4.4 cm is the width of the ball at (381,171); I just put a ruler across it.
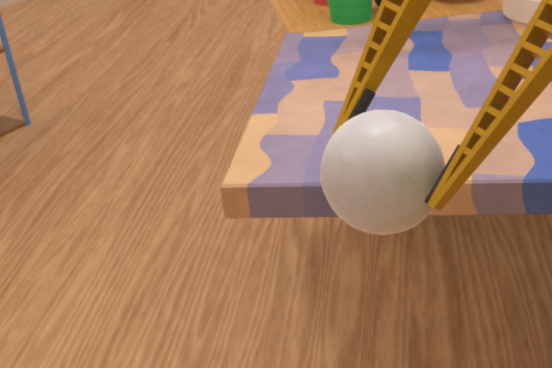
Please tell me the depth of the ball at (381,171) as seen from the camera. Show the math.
Actual size ≈ 4.4 cm (as stated)
Edge pixels: (323, 157), (433, 185)
Size in the image = sqrt((433 - 323)^2 + (185 - 157)^2) = 114 px
Focal length ≈ 730 px
Depth = focal length * actual size / size in the image = 730 * 4.4 / 114 = 28.2 cm
